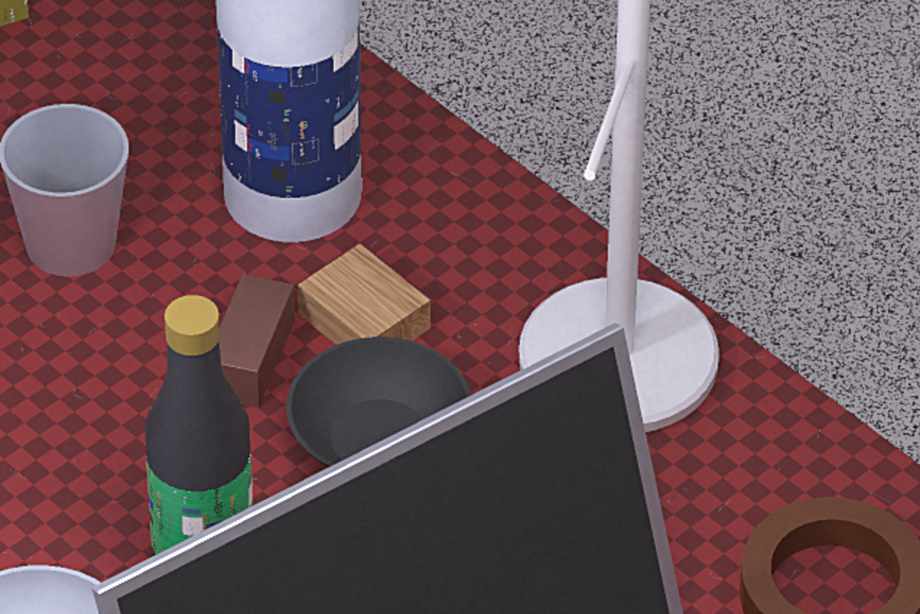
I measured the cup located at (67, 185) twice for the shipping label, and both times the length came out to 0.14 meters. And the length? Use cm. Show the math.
True span = 14.0 cm (from the question)
Answer: 14.0 cm
